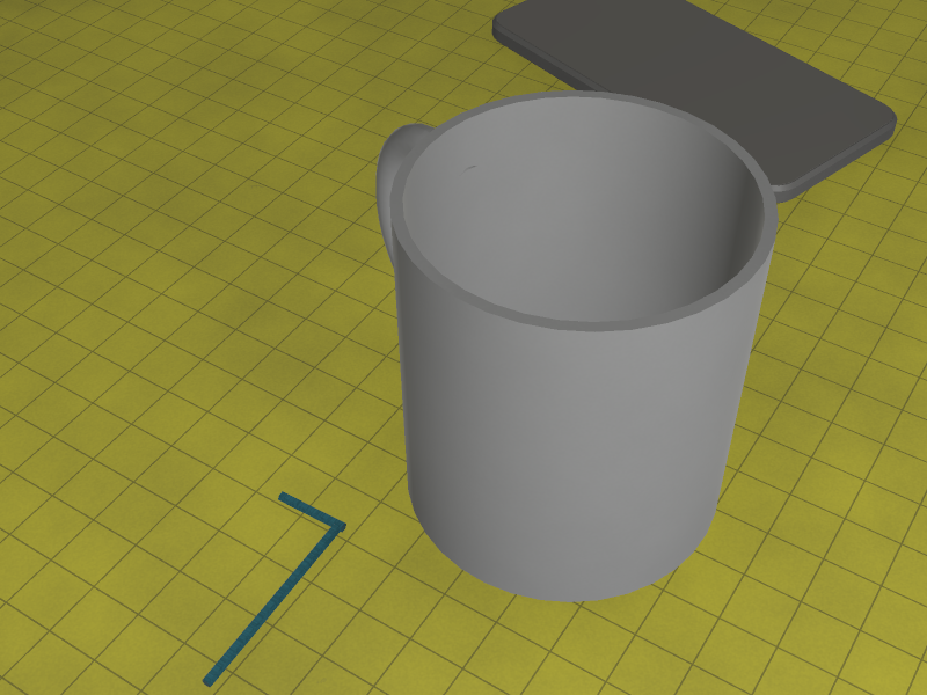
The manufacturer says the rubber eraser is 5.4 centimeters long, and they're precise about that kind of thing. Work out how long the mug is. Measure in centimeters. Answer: 13.1 centimeters
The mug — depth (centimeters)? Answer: 27.1 centimeters
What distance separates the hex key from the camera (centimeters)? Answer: 32.5 centimeters
